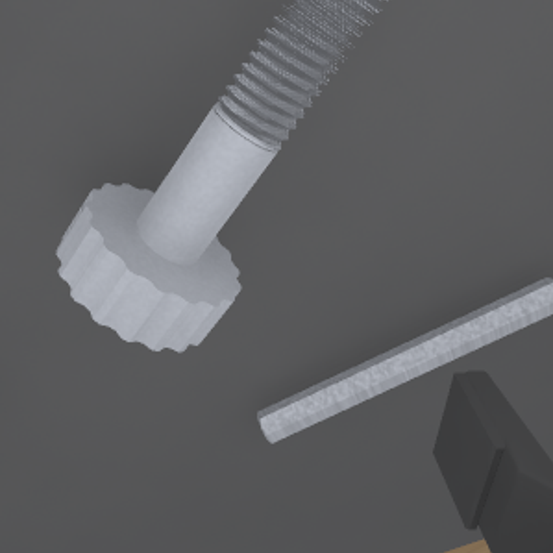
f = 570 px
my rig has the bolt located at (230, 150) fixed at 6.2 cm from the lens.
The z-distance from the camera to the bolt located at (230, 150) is 6.2 cm.
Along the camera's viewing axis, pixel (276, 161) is 8.3 cm out.
